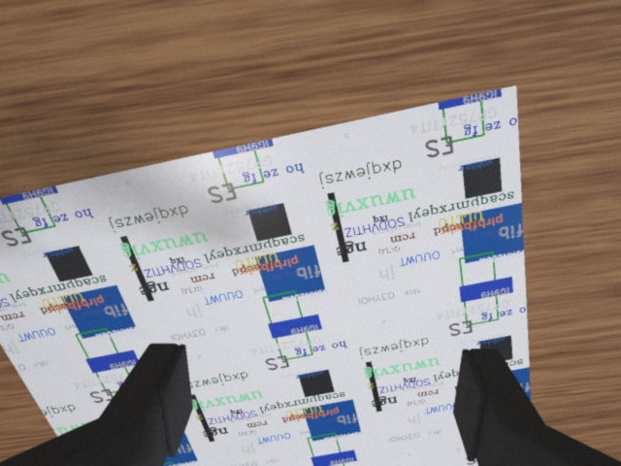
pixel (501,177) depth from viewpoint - 7 inches
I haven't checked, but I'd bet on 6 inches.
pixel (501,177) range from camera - 7 inches
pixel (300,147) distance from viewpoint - 7 inches
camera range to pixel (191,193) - 7 inches
